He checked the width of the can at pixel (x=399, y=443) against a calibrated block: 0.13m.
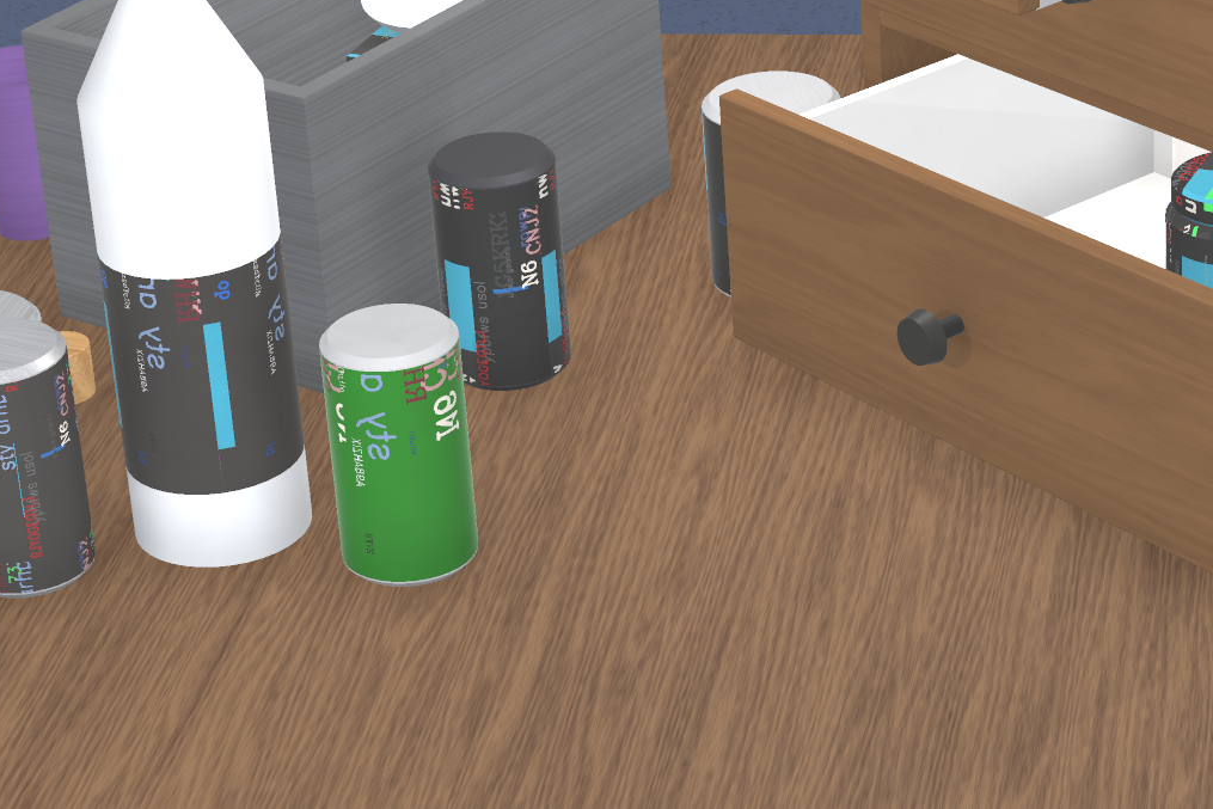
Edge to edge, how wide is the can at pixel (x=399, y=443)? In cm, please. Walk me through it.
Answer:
Real size = 13.0 cm (your figure)
So the width is 13.0 cm.
